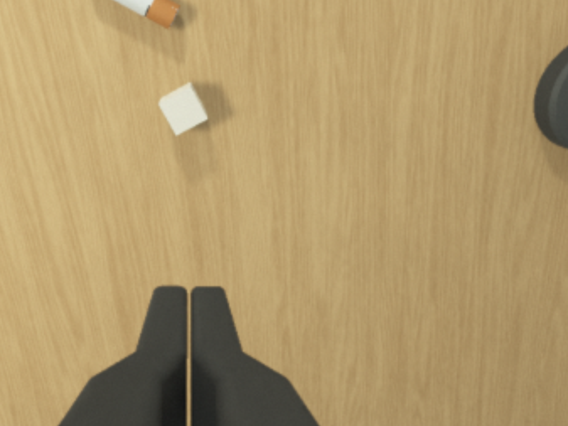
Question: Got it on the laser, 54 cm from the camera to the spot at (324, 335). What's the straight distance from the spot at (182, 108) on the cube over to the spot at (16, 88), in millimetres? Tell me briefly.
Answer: 151 millimetres

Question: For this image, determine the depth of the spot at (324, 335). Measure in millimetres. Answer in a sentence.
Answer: That's 540 millimetres.

